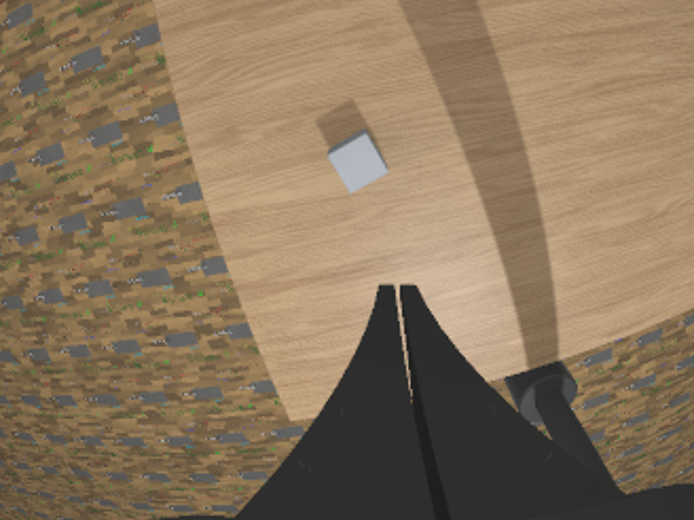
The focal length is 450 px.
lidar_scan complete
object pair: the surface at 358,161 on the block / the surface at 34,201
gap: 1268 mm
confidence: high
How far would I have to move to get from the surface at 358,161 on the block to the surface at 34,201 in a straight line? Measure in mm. 1268 mm.
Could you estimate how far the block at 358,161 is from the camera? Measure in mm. 440 mm.
